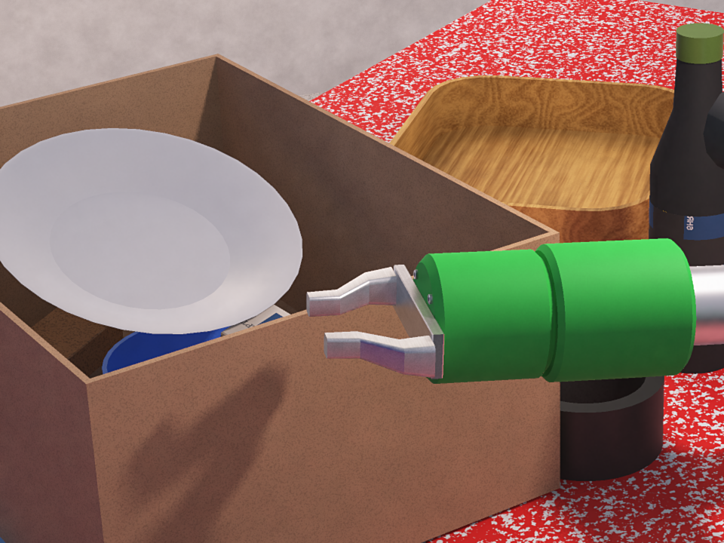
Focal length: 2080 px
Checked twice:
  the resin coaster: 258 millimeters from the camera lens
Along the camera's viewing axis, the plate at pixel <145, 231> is 1341 millimeters out.
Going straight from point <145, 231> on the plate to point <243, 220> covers 65 millimeters.
